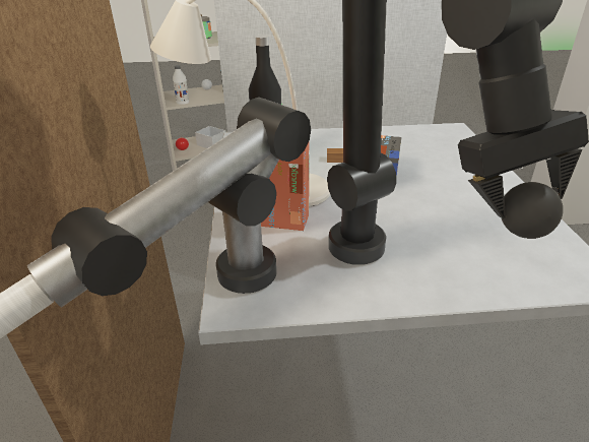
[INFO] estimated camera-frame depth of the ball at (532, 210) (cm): 50
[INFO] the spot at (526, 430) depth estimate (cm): 148
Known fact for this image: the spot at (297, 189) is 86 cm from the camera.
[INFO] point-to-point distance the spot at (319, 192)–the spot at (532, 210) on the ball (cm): 54
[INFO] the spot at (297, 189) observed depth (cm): 86
